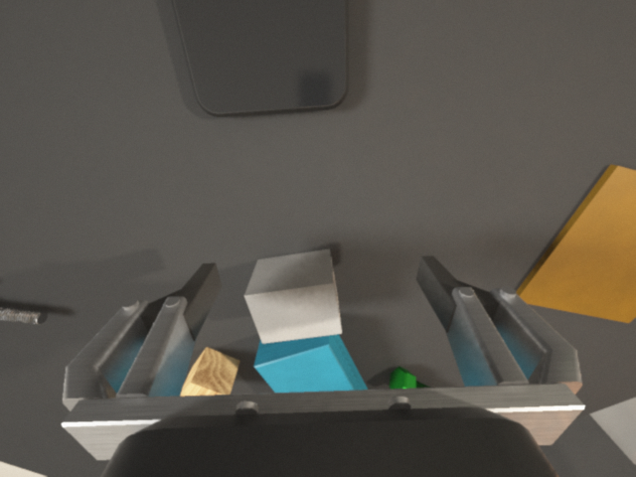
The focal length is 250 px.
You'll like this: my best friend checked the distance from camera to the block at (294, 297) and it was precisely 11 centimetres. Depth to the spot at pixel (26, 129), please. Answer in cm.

11

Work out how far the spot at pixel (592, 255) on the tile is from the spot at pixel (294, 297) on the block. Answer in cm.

16

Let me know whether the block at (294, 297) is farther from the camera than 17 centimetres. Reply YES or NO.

NO

